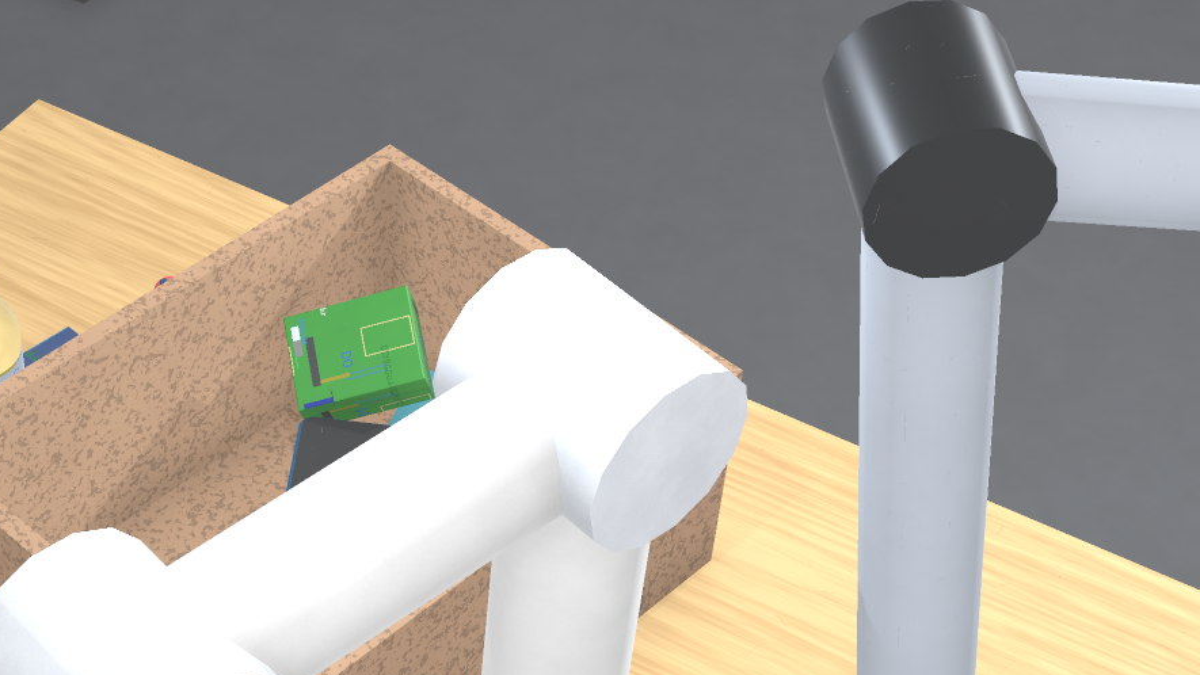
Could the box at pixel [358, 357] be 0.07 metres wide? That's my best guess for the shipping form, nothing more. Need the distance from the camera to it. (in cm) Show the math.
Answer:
Physical size: about 8.4 cm
Opposite edges: (293, 374), (422, 341)
Size in the image = sqrt((422 - 293)^2 + (374 - 341)^2) = 133 px
Focal length: about 2410 px
Depth = focal length * physical size / size in the image = 2410 * 8.4 / 133 = 152.2 cm
